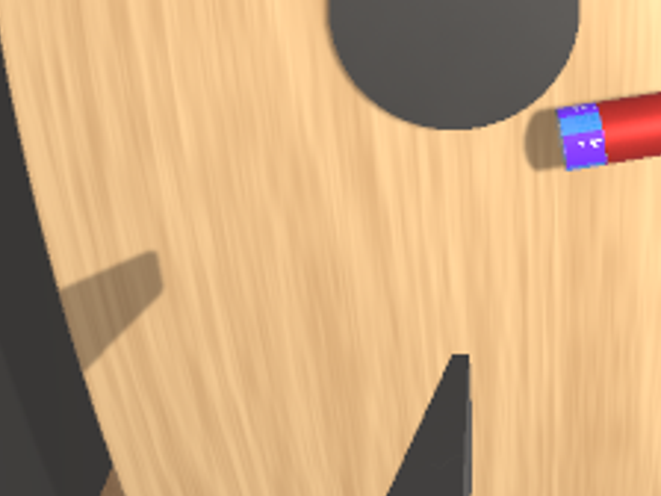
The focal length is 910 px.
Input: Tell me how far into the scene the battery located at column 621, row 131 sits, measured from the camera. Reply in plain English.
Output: Somewhere near 33.6 cm.
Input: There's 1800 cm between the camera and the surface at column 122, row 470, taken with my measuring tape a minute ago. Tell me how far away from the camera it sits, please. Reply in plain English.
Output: 1800 cm can't be right. It looks like about 47.8 cm.
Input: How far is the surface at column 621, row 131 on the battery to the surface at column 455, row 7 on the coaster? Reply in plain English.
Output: It comes to 8.1 cm.
